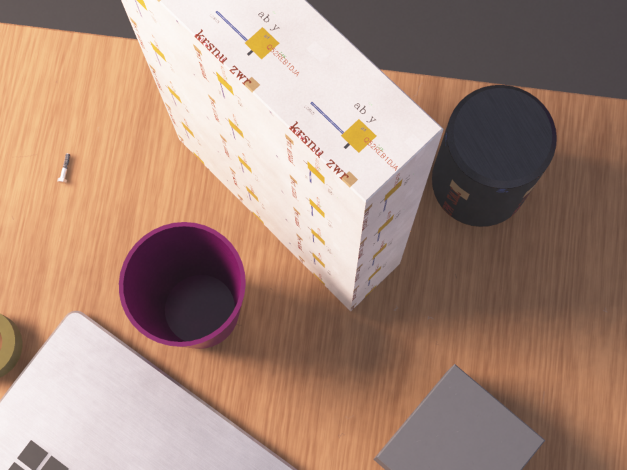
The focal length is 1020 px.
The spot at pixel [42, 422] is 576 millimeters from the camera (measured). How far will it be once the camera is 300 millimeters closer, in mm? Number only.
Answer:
276
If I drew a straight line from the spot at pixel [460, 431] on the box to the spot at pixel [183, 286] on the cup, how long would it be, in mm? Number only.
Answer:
181
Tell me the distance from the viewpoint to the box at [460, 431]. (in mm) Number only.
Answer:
541
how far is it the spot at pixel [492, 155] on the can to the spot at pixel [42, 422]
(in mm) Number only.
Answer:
289
